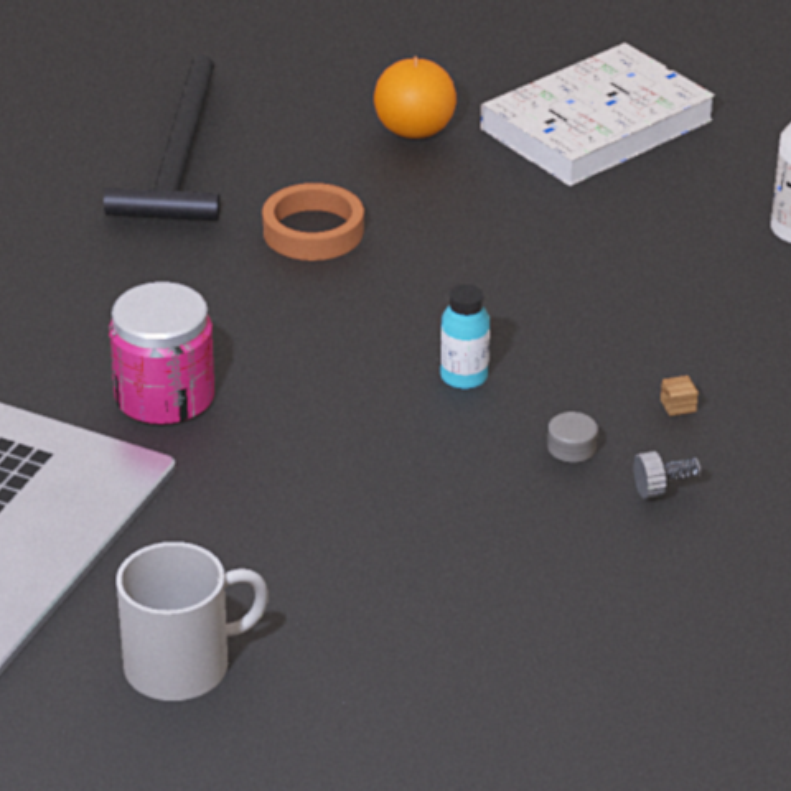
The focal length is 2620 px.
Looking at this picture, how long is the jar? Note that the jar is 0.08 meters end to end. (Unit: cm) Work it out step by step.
Actual size = 8.0 cm, as given
No estimate is needed, so the answer is 8.0 cm.
